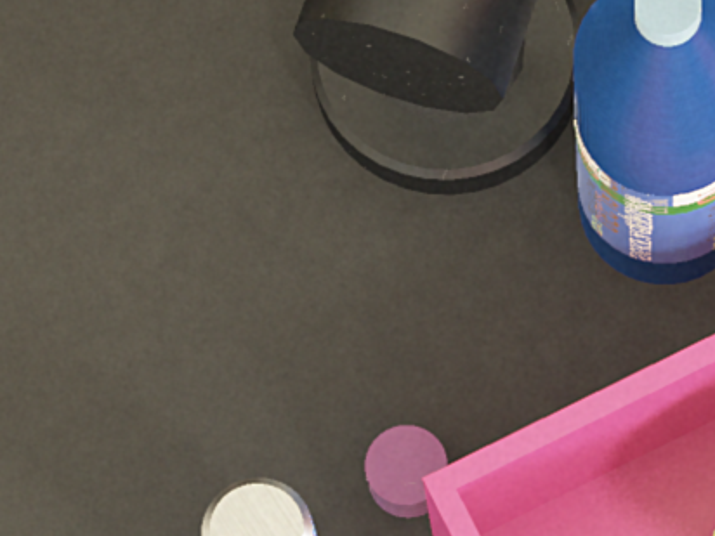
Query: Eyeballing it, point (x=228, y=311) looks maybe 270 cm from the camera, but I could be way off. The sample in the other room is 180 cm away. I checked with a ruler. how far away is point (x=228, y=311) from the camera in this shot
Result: About 248 cm from the camera.
